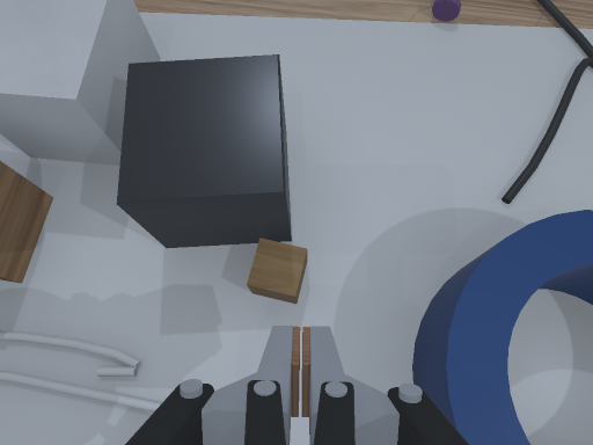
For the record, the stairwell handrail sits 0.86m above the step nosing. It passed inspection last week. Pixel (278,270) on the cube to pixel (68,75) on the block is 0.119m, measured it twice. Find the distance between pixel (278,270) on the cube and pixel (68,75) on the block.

0.119m

